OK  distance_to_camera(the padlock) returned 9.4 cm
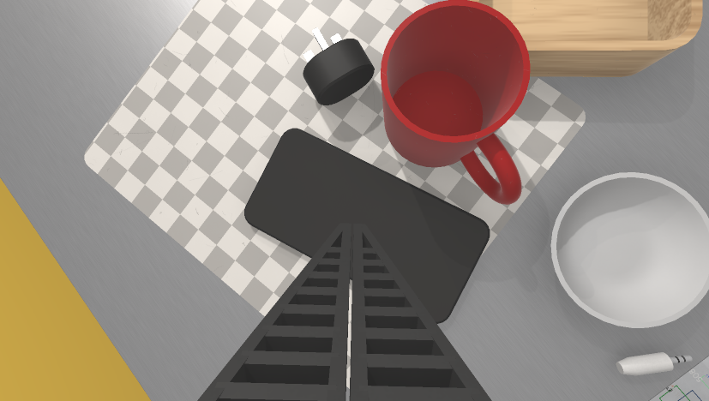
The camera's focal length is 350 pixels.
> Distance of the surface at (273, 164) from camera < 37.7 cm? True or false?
True
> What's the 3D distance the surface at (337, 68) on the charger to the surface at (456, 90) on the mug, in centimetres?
Roughly 8.3 cm.
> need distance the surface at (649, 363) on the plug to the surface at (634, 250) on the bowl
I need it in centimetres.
Somewhere around 6.7 cm.
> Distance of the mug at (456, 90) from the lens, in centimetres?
Estimated at 23.9 cm.
